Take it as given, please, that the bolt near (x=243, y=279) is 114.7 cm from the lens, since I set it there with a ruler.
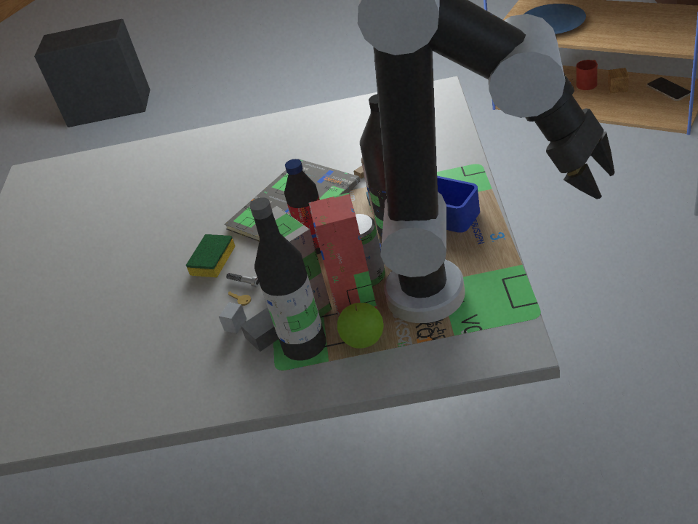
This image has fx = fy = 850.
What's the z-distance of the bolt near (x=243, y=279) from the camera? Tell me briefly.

I'll go with the given 114.7 cm.

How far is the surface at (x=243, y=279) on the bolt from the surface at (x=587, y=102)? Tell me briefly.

I get 131.5 cm.

